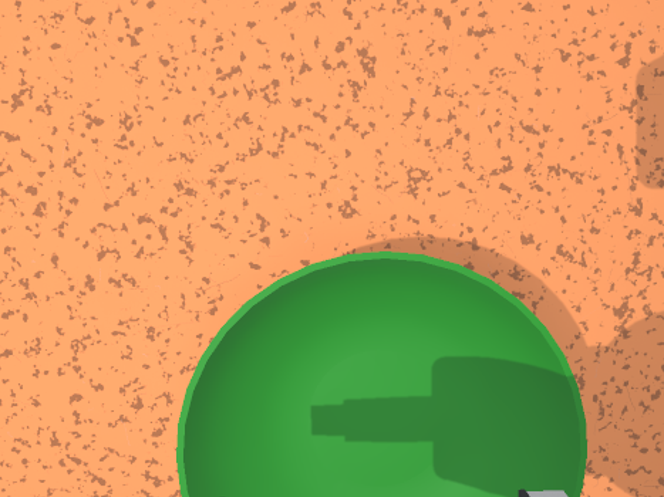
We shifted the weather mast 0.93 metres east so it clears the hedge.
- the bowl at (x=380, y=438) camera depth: 0.251 metres
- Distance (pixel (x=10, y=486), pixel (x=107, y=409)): 0.066 metres
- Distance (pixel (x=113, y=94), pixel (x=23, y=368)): 0.144 metres
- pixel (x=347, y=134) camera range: 0.248 metres
